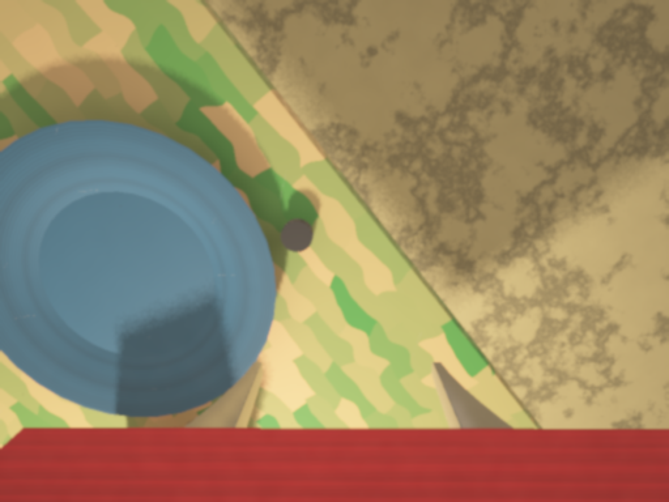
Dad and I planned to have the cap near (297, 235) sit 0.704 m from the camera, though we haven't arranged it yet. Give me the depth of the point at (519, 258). 1.064 m
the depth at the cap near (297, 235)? 0.344 m
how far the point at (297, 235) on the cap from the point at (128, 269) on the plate 0.152 m
